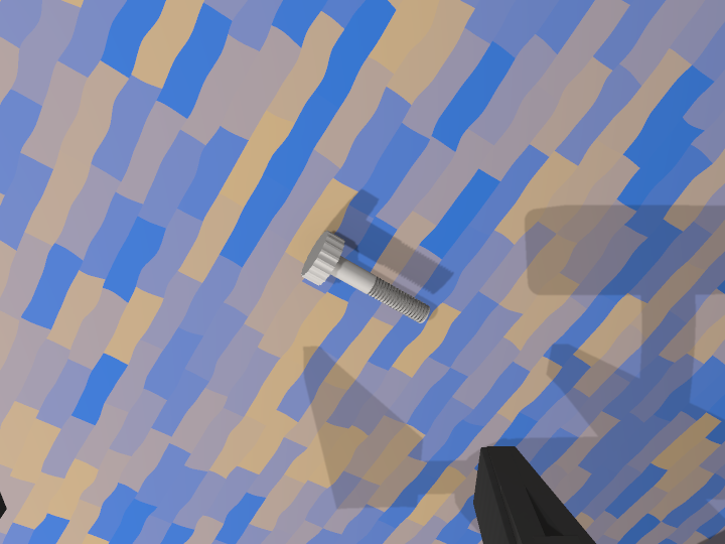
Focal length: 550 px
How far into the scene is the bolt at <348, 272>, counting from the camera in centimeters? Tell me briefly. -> 20.1 cm, roughly.
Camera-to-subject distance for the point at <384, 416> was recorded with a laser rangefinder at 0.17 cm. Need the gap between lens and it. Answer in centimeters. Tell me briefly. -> About 24.4 cm, going by the photo. Is 0.17 cm a typo?
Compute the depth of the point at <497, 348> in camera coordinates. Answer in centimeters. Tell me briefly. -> The camera is 23.3 cm from the point at <497, 348>.
